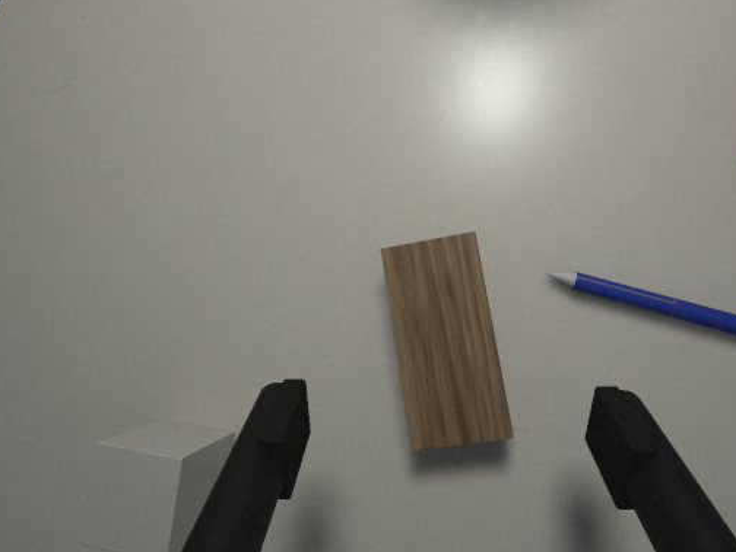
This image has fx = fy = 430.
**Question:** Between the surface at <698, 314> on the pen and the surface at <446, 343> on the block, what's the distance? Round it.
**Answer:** 9 cm

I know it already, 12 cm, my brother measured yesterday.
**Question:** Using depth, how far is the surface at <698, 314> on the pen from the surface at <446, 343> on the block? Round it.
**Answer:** 12 cm

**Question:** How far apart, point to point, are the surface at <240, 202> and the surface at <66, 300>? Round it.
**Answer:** 13 cm

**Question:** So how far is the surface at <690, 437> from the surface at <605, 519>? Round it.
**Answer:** 6 cm

